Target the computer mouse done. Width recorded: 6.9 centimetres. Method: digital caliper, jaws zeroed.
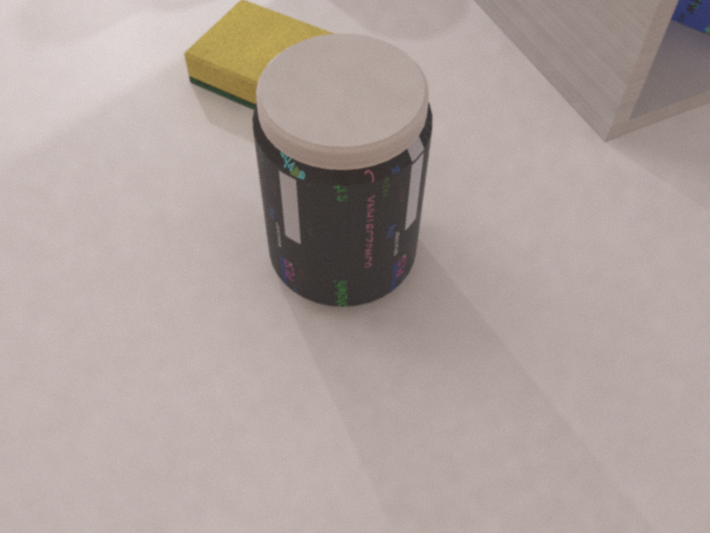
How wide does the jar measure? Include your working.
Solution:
Distance from the camera ≈ 38.0 cm
Endpoints: (257, 158), (425, 180)
Size in pixels = √((425 - 257)² + (180 - 158)²) = 169 px
Focal length ≈ 770 px
True size = distance from the camera × size in pixels / focal length = 38.0 × 169 / 770 = 8.3 cm
